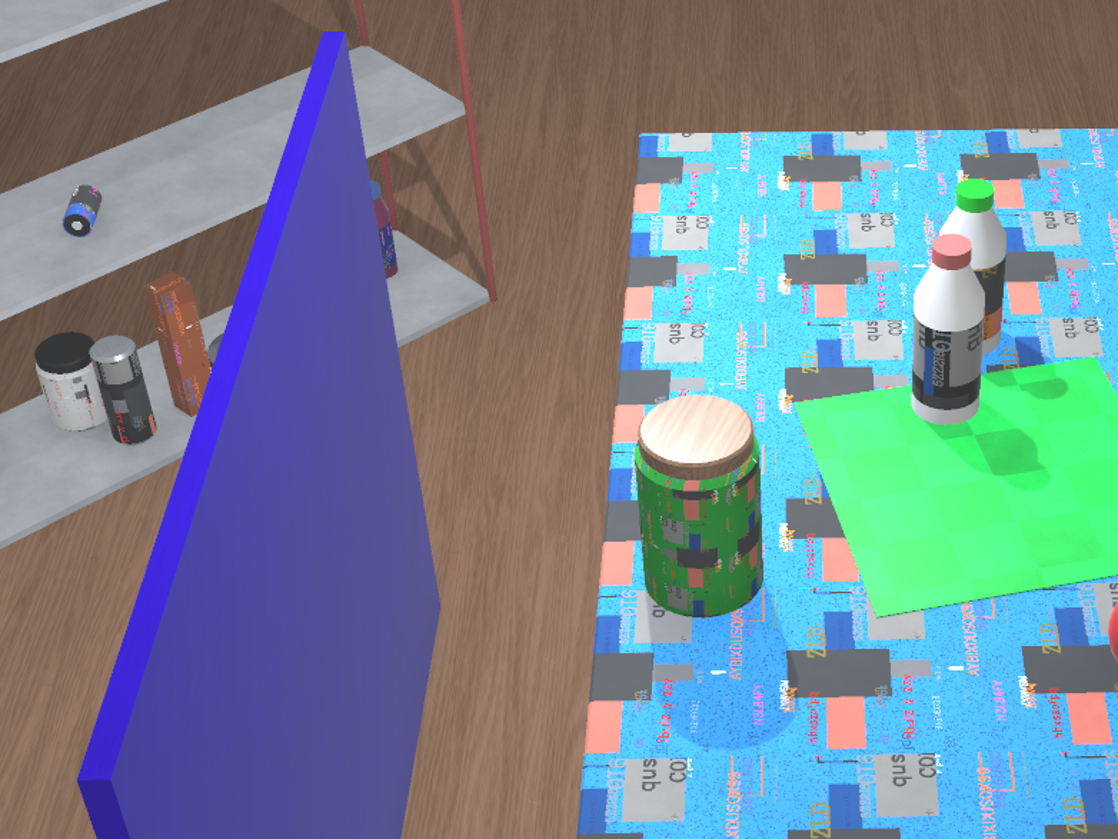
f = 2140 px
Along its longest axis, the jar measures 0.16 m.
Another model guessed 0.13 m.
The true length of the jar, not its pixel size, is 0.16 m.
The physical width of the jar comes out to 0.08 m.
